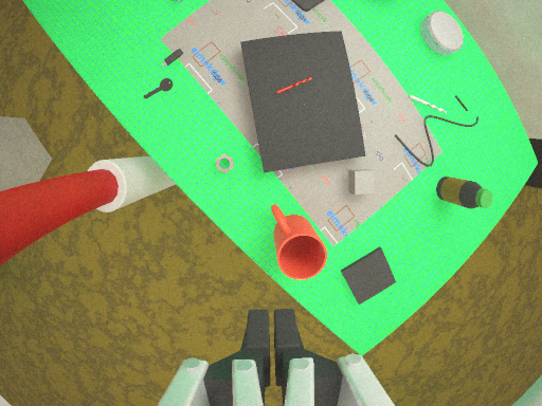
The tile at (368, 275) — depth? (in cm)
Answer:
46.3 centimeters.
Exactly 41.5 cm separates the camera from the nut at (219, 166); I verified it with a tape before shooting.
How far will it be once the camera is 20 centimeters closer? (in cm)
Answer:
21.5 centimeters.
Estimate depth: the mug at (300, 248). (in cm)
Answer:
45.4 centimeters.
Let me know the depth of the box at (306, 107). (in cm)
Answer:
38.4 centimeters.
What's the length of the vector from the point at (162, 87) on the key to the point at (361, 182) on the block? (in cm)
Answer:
35.2 centimeters.
